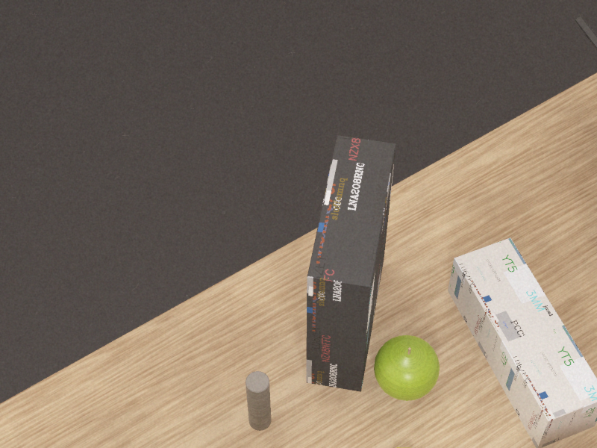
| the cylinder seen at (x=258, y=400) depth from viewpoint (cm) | 116 |
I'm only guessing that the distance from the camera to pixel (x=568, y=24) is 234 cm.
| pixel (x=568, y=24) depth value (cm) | 248 |
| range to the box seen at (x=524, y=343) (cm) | 120 |
